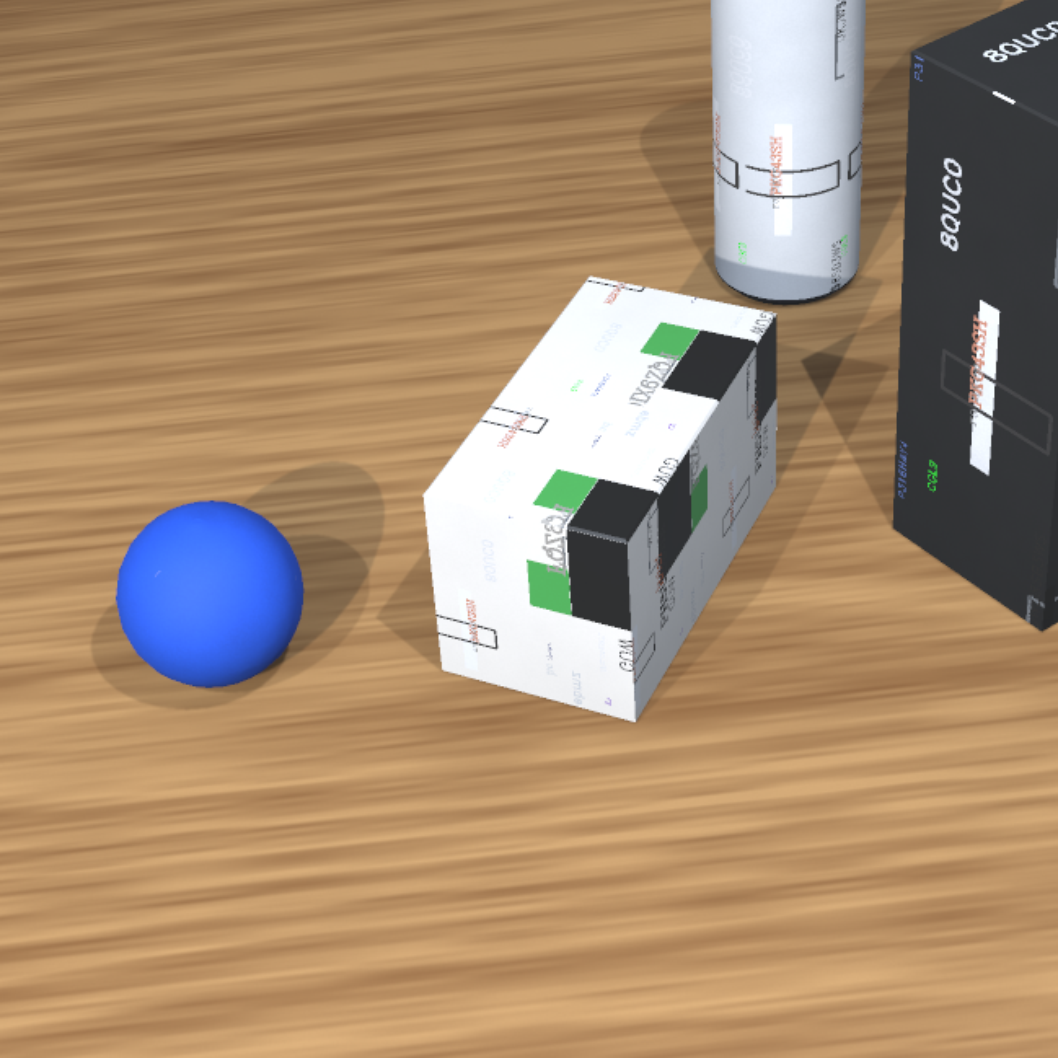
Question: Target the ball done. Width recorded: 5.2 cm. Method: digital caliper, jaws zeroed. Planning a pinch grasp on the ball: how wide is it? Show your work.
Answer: True size = 5.2 cm (given)
Answer: 5.2 cm
